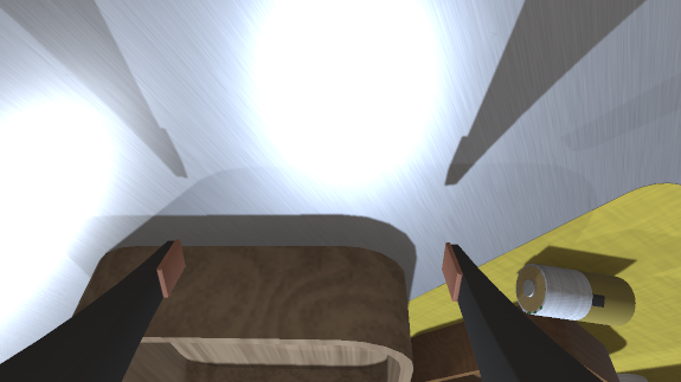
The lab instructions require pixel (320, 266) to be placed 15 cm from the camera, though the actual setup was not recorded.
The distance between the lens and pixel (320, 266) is 20.3 cm.
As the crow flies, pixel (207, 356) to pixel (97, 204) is 19.8 cm.
